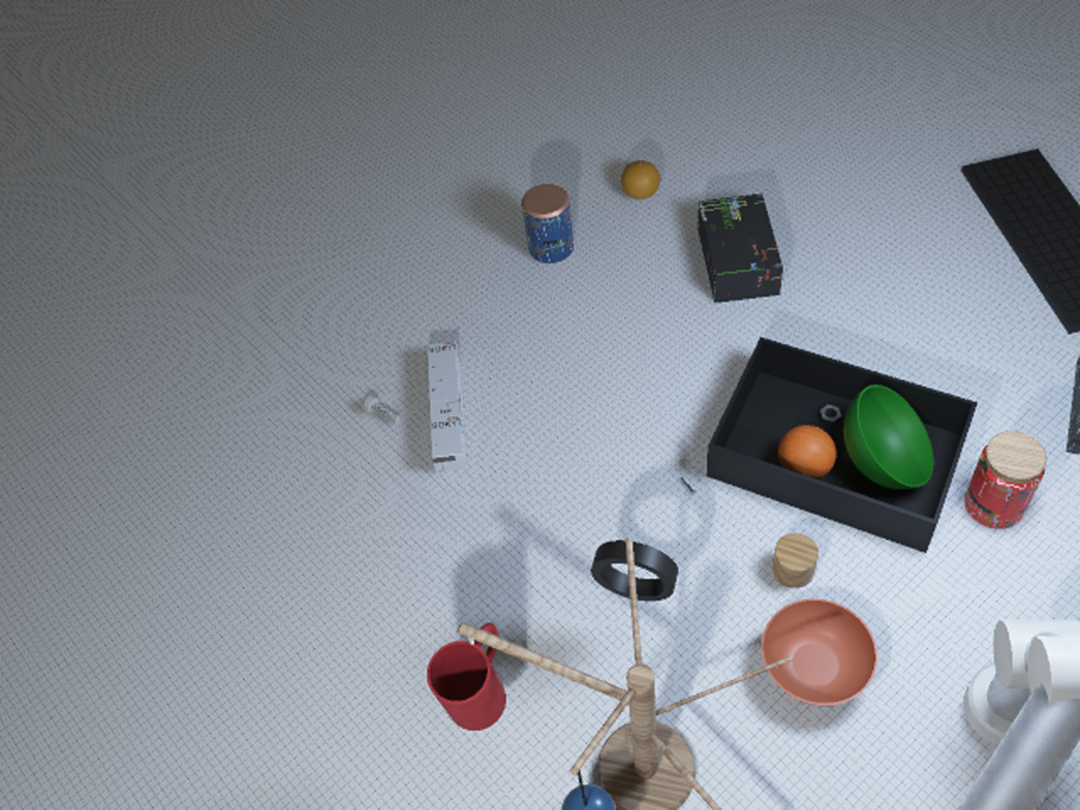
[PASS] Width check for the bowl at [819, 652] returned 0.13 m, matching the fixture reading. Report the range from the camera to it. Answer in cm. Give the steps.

Real size = 13.0 cm, as given
Endpoints: (761, 653), (876, 653)
Size in the image = 876 - 761 = 115 px
Focal length ≈ 1130 px
Distance from the camera = focal length · real size / size in the image = 1130 · 13.0 / 115 = 127.7 cm
